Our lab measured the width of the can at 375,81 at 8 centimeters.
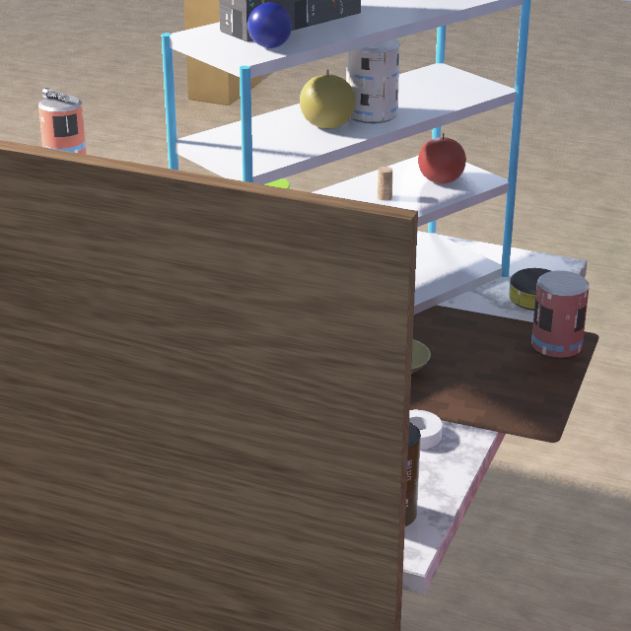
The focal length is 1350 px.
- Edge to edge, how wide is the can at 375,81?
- 8 centimeters
